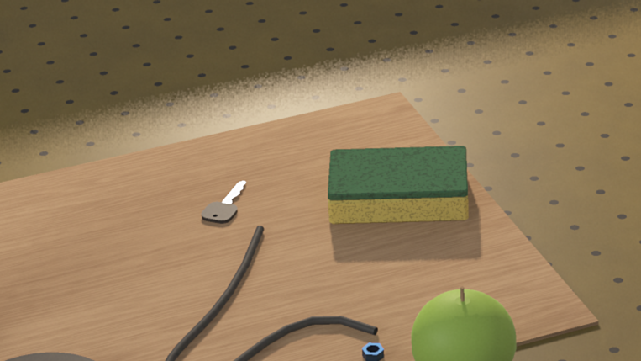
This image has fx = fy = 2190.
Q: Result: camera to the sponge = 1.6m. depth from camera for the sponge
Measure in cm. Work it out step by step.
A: Distance ≈ 160.0 cm (your figure)
There's nothing to calculate: the depth is 160.0 cm.
